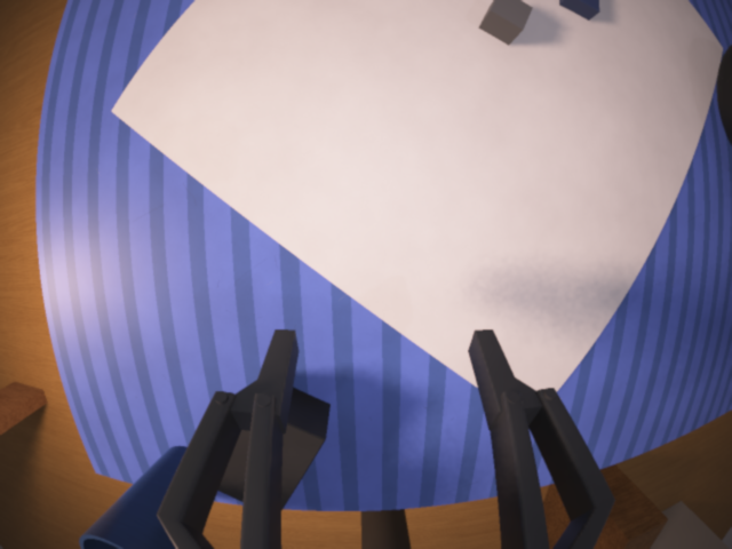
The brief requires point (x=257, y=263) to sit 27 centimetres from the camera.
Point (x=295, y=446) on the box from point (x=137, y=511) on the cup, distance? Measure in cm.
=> 10.9
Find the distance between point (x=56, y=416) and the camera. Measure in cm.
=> 108.4
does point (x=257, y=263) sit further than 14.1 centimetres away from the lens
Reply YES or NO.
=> YES
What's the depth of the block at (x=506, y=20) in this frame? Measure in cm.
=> 15.4
